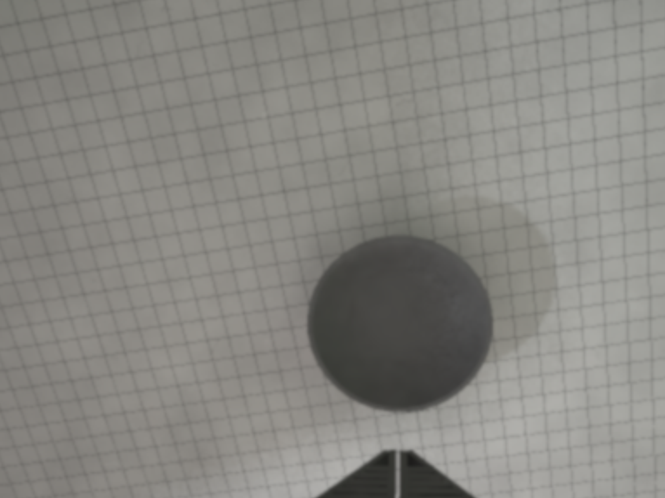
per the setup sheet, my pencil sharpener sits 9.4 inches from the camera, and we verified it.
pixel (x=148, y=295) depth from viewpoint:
11.6 inches
